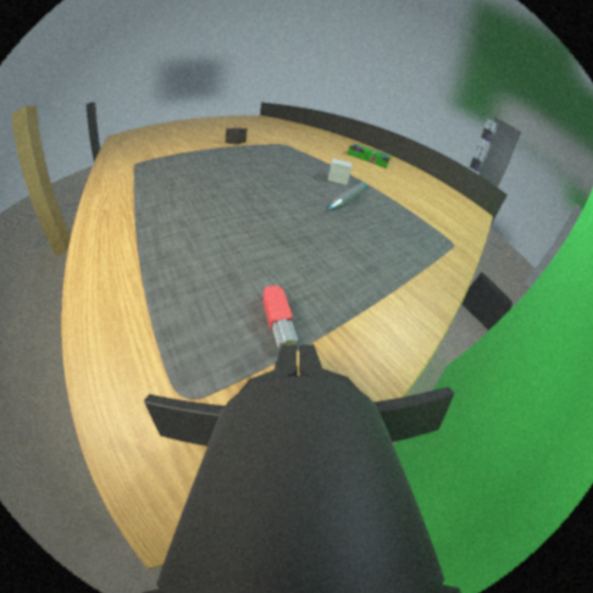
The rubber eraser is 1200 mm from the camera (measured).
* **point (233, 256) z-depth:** 186 mm
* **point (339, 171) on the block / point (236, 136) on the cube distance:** 317 mm
